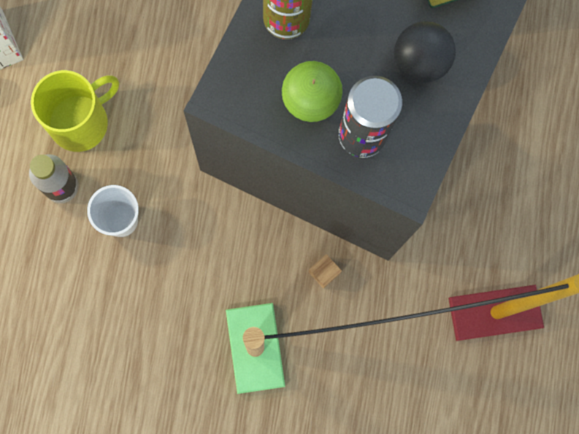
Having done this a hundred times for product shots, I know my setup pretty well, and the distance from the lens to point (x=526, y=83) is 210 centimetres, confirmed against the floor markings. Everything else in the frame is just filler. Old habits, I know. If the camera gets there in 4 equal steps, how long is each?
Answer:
52.5 centimetres.
